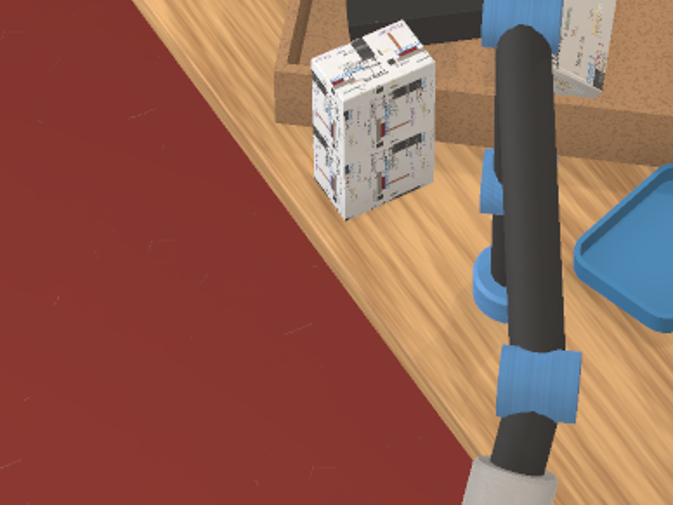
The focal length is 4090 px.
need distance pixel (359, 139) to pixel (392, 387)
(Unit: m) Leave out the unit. 1.03
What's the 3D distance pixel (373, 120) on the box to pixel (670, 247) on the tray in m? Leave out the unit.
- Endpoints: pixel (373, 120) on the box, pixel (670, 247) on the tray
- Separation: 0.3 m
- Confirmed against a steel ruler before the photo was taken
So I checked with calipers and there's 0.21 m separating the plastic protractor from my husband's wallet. 0.3
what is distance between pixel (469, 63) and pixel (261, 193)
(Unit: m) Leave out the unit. 1
